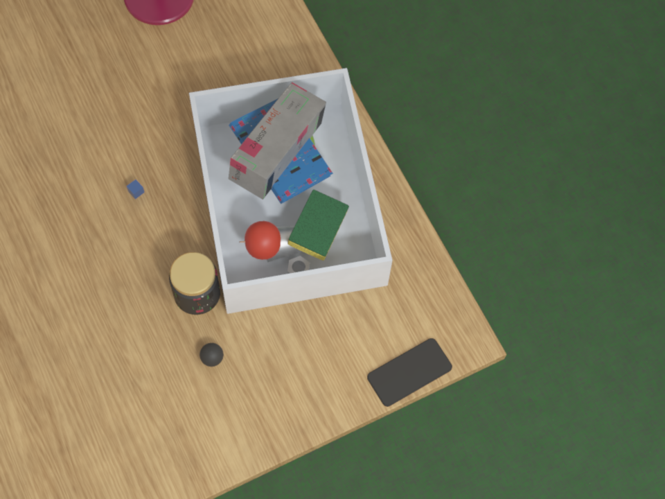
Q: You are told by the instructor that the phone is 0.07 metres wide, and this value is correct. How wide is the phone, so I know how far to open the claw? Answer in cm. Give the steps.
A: True size ≈ 7.0 cm (your figure)
No estimate is needed, so the answer is 7.0 cm.
